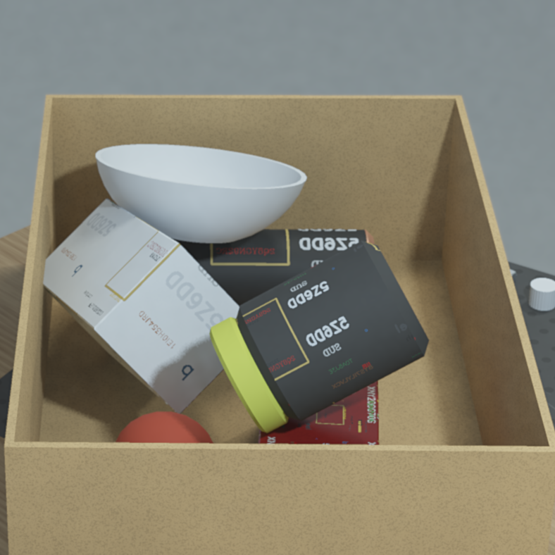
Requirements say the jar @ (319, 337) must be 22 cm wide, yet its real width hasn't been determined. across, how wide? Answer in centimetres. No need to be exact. 6 cm
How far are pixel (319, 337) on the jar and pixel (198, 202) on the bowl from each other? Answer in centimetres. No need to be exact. 18 cm
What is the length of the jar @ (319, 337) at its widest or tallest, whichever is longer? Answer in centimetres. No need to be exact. 10 cm
